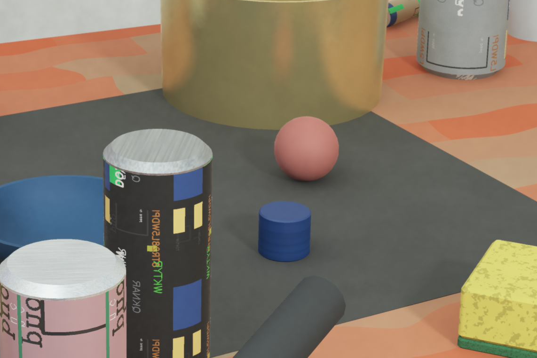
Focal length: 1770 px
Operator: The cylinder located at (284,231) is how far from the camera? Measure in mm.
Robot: about 1046 millimeters
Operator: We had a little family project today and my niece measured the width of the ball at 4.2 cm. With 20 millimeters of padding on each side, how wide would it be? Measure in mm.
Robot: 82 millimeters
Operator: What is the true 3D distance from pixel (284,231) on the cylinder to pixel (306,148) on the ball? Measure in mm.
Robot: about 114 millimeters
